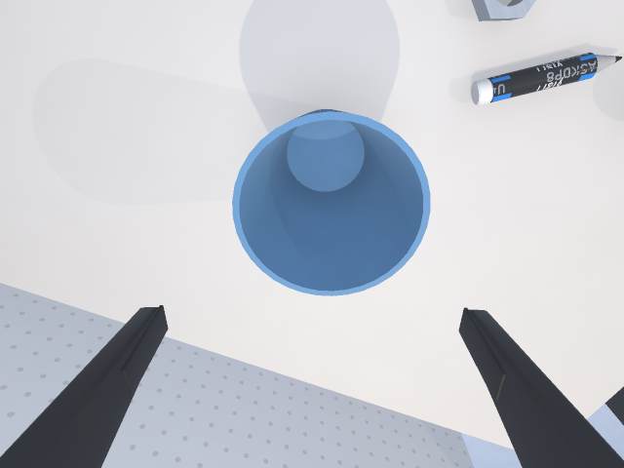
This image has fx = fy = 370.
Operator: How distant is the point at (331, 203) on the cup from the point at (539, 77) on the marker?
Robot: approximately 14.7 centimeters
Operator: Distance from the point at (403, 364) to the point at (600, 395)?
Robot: approximately 19.9 centimeters
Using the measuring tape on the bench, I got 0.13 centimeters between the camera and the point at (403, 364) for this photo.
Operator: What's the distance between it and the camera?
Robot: It looks closer to 34.5 centimeters, so I'd double-check that 0.13 centimeters.
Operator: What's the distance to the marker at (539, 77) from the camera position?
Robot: approximately 22.3 centimeters
